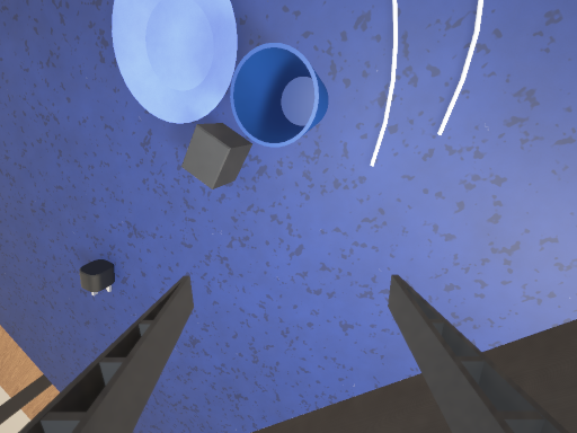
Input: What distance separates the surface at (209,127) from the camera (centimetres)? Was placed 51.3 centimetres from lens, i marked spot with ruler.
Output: It's 51.3 centimetres, as stated.
